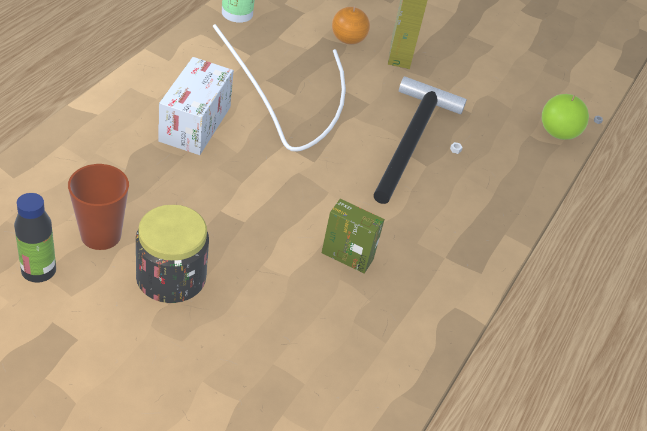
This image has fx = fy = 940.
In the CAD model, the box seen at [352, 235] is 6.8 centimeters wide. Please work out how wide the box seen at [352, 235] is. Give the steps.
Actual span = 6.8 cm (as stated)
So the width is 6.8 cm.
